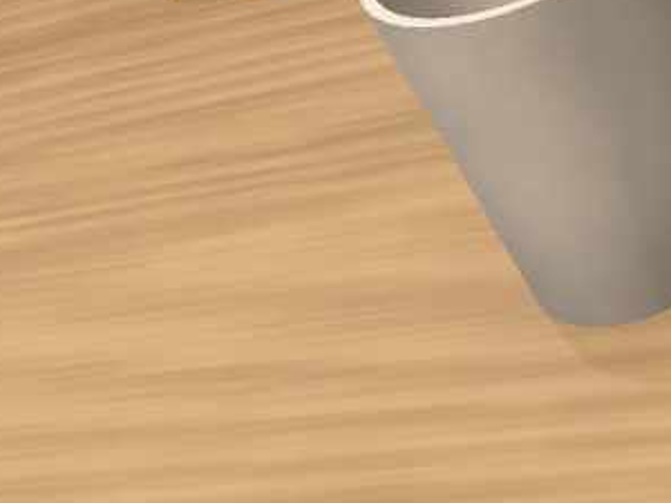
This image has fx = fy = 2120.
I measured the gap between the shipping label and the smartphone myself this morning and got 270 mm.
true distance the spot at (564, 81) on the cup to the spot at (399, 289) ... 101 mm
